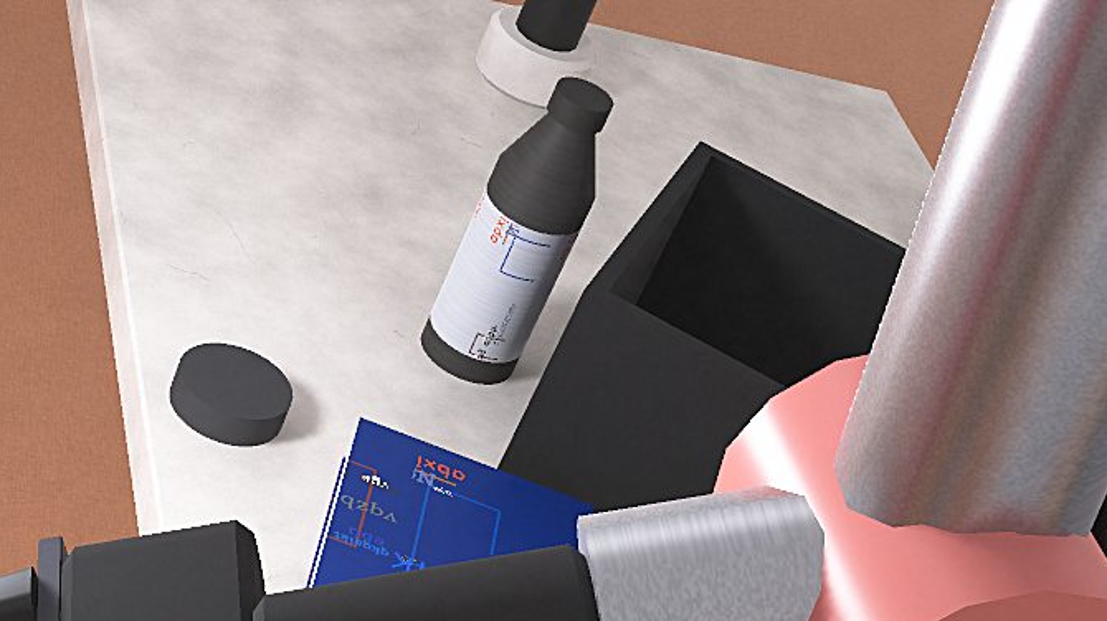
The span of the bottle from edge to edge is 5.1 cm.
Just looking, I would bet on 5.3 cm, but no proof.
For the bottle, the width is 5.1 cm.
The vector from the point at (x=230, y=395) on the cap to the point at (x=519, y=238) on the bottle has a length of 17.4 cm.
